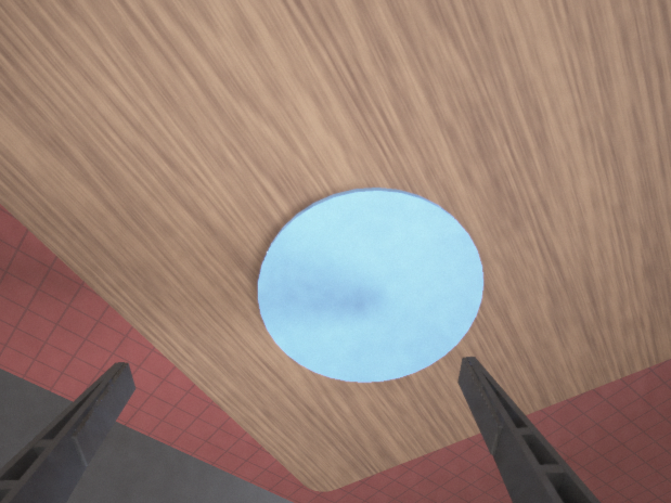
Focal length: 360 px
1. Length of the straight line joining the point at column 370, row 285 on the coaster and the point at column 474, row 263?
0.041 meters.
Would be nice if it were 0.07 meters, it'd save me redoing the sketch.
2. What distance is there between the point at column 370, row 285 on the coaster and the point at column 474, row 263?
0.041 meters.
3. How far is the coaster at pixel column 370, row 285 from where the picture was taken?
0.143 meters.
